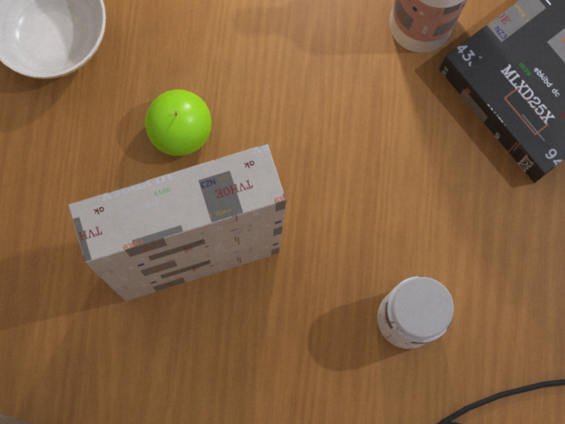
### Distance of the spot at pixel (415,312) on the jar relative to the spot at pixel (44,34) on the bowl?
approx. 55.7 cm

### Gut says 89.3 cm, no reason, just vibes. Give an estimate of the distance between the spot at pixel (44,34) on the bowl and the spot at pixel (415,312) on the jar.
approx. 55.7 cm

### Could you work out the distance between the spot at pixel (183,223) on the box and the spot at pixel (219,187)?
approx. 4.5 cm

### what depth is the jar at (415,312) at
approx. 118.8 cm

